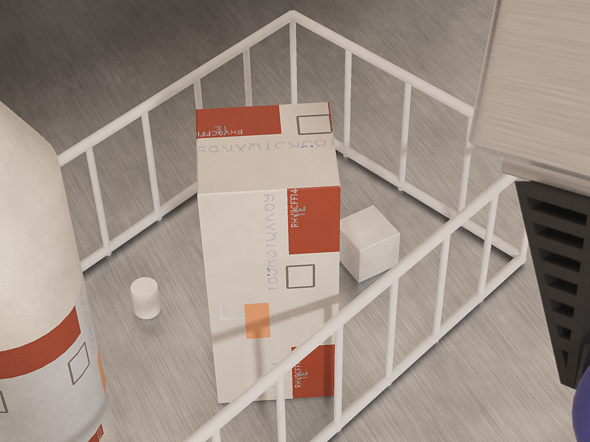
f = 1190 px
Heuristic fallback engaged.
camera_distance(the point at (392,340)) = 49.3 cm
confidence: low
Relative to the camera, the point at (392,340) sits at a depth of 73.4 cm.
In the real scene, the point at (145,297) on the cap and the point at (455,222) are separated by 21.7 cm, point to point.
